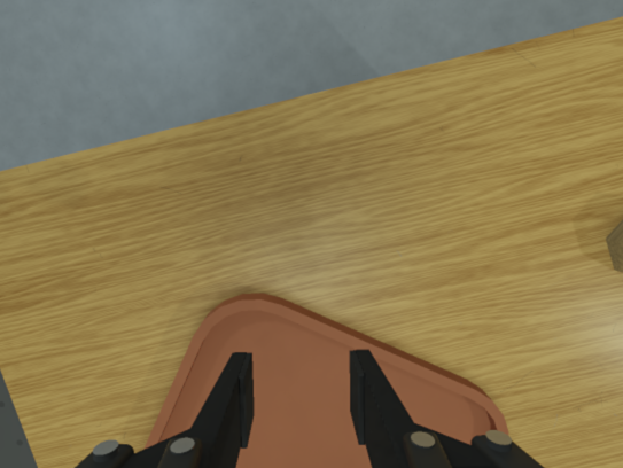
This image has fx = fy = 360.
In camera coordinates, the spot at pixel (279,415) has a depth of 241 mm.
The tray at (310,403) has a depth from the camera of 240 mm.
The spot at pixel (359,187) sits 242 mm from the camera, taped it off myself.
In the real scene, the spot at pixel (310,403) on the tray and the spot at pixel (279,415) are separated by 25 mm, point to point.
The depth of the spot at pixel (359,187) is 242 mm.
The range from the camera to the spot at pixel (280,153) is 237 mm.
